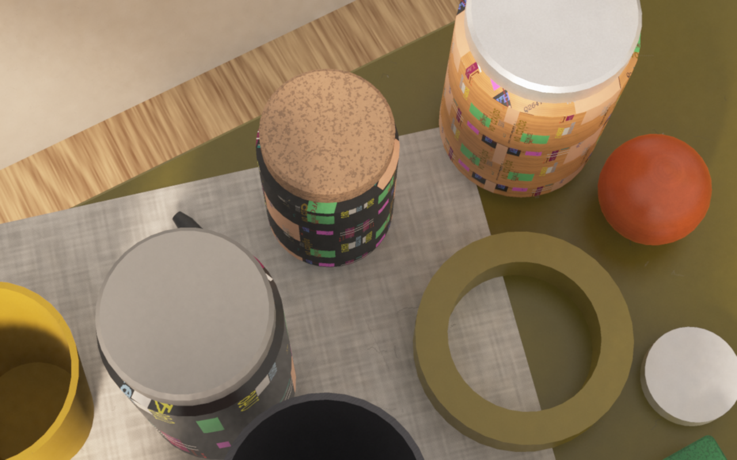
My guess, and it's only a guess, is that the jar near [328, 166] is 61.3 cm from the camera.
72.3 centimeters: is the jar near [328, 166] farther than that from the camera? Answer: No.
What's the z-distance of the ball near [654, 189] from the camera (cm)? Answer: ~61.2 centimeters.
